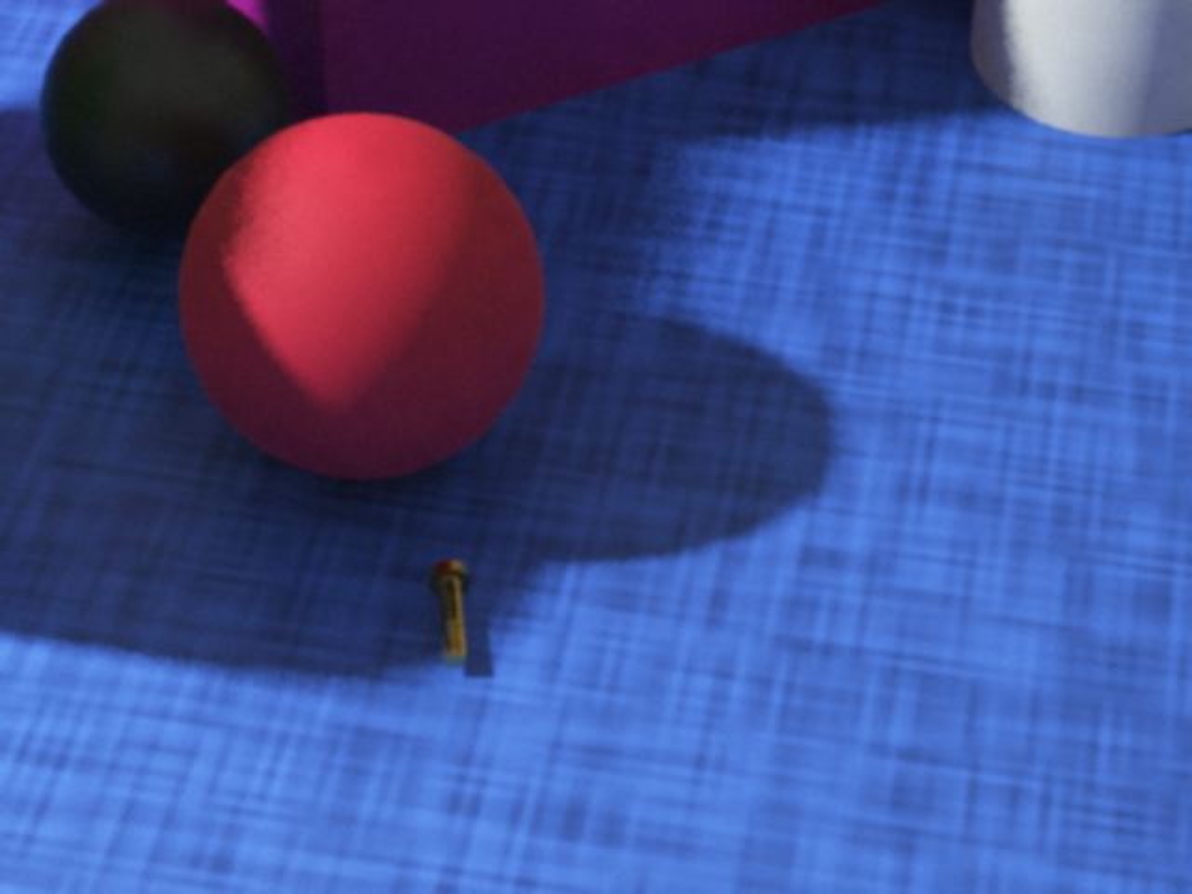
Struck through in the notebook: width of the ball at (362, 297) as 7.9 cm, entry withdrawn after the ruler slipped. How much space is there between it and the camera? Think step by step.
Physical size: about 6.5 cm
Edges: (179, 297), (542, 297)
Size in pixels = 542 - 179 = 363 px
Focal length: about 3010 px
Distance from the camera = focal length * physical size / size in pixels = 3010 * 6.5 / 363 = 53.9 cm
